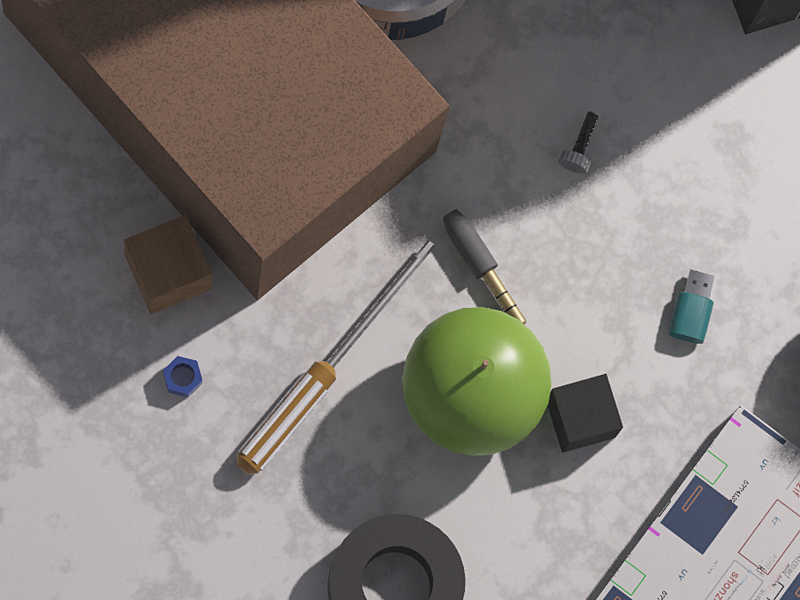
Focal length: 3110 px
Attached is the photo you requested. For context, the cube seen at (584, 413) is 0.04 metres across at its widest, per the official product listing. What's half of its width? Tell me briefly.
That comes to 0.02 metres.

